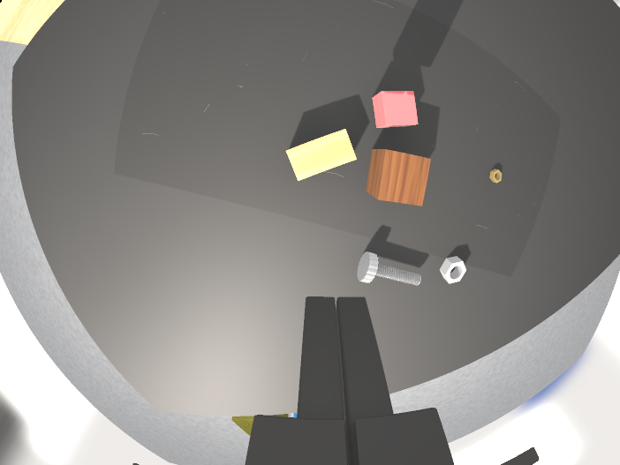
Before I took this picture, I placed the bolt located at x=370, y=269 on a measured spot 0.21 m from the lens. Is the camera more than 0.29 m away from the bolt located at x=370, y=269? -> No.
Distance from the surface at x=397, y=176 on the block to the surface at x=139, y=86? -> 0.261 m.
